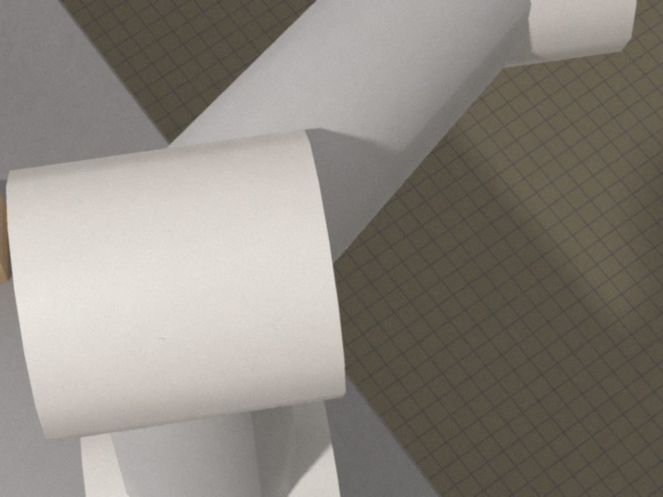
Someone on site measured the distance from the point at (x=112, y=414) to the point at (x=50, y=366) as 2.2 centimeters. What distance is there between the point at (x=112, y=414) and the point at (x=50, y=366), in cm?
From what you told me, 2.2 centimeters.
